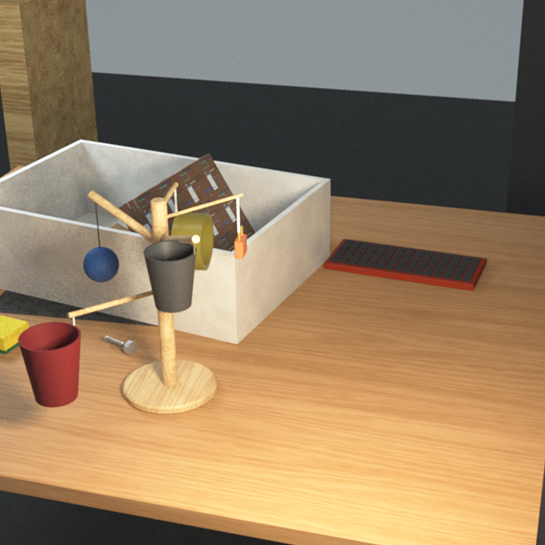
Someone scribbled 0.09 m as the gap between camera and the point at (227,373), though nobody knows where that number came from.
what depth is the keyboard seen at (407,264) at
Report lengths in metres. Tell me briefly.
Roughly 2.13 m from the viewpoint.
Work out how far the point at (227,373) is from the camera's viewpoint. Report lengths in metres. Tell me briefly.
1.79 m from the camera.
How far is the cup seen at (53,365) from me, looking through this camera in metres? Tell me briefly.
About 1.51 m from the camera.
